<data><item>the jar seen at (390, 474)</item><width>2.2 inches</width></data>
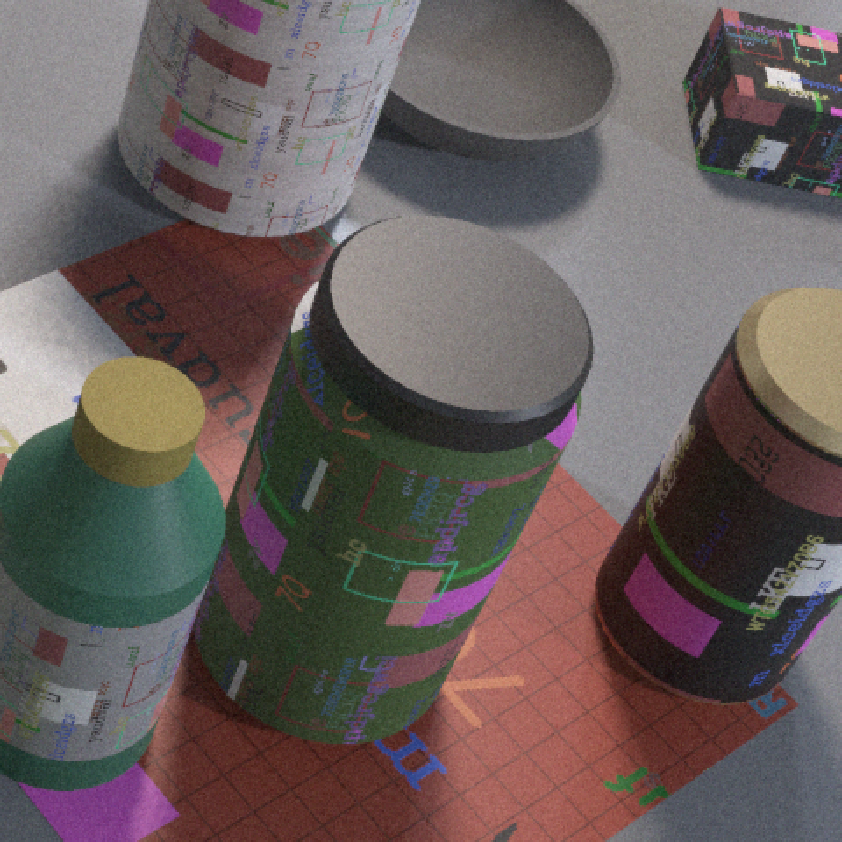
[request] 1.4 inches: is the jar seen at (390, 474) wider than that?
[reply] yep
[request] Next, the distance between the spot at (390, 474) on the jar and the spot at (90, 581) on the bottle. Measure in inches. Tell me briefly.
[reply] Straight line: 2.3 inches.
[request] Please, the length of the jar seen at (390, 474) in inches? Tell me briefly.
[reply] 4.6 inches.
